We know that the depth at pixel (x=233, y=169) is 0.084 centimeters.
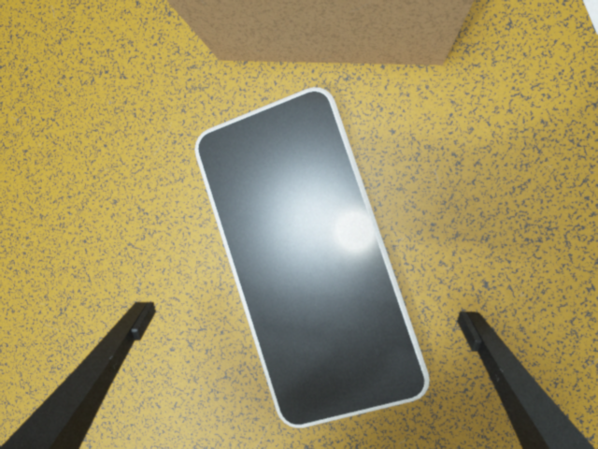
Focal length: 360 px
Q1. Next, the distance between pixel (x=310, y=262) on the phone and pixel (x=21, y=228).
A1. 16.4 centimeters

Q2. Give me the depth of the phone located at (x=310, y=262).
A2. 16.2 centimeters

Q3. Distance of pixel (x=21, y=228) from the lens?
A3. 20 centimeters

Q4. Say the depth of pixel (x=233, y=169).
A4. Roughly 16.9 centimeters. The 0.084 centimeters figure must have the wrong number or unit.

